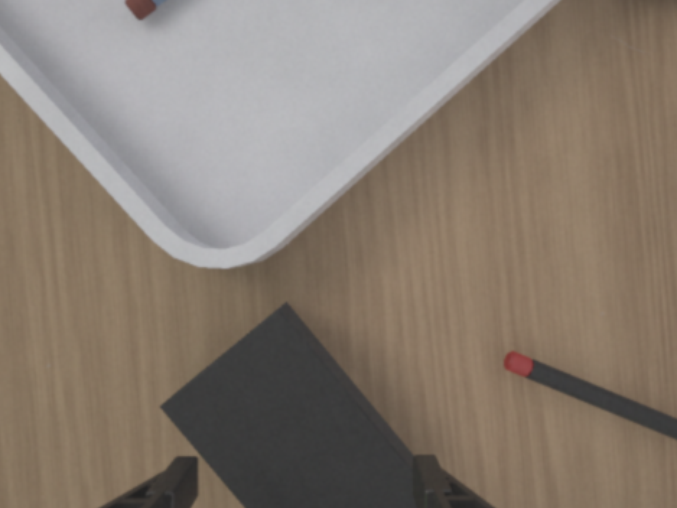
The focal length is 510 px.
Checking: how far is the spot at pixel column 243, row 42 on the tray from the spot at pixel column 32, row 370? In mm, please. 147
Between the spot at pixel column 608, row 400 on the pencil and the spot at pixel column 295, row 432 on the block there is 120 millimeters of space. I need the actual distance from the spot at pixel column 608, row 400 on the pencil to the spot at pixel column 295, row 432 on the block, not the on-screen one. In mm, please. 120
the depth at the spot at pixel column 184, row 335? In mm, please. 198
